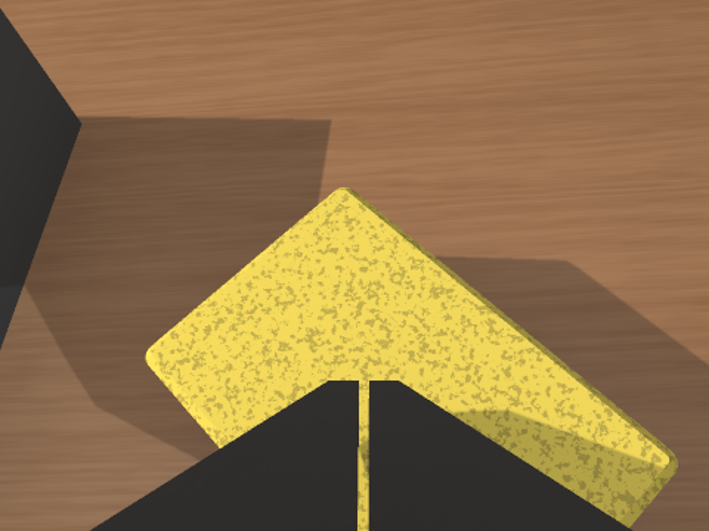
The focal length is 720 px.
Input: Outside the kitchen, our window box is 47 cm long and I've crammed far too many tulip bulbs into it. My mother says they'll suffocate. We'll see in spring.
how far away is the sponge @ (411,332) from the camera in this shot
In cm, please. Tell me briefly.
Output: Depth: 14.9 cm.
